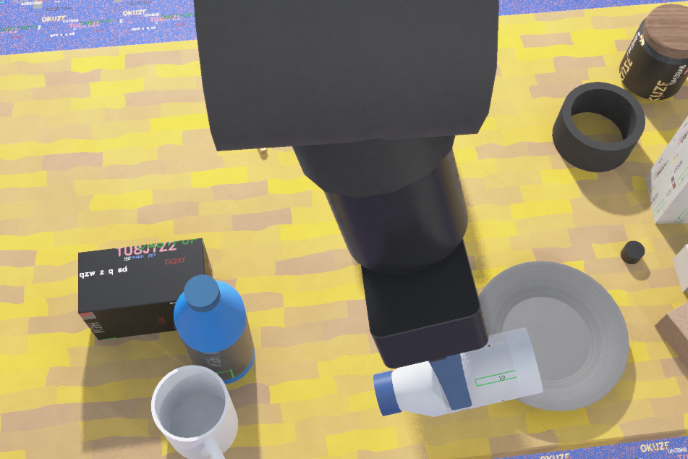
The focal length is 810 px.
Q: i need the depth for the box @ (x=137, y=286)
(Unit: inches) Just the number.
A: 31.6
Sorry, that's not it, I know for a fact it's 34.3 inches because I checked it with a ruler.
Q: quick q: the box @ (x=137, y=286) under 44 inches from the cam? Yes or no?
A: Yes.
